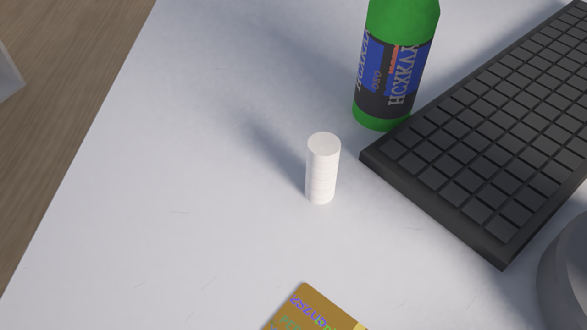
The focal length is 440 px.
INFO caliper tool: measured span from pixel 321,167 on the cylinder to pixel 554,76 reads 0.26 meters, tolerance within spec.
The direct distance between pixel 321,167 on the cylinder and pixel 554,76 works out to 0.26 meters.
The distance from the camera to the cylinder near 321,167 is 0.29 meters.
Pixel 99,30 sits 1.78 meters from the camera.
